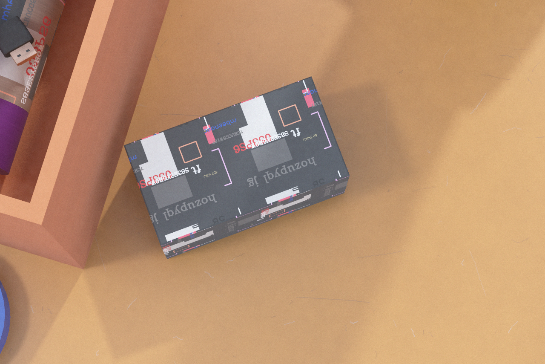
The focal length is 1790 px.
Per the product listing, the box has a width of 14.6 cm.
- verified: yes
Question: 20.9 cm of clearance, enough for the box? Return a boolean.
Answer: true

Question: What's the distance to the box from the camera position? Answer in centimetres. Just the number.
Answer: 129.9

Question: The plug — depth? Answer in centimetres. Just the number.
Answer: 131.6

